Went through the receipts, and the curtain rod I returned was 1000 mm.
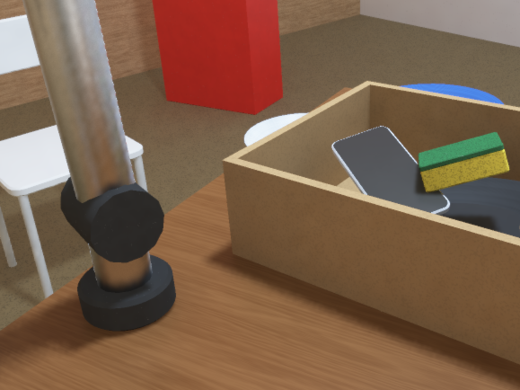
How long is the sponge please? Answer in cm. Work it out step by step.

Distance from the camera ≈ 70.5 cm
Edge pixels: (421, 173), (503, 151)
Size in pixels = √((503 - 421)² + (173 - 151)²) = 85 px
Focal length ≈ 680 px
Real size = distance from the camera · size in pixels / focal length = 70.5 · 85 / 680 = 8.8 cm
